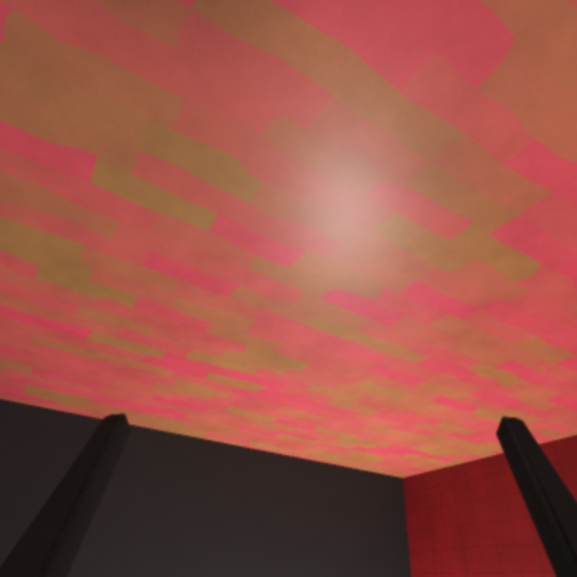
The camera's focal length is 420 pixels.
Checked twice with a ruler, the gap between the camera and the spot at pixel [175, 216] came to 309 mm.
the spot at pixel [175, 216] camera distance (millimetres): 309
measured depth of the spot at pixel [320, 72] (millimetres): 215
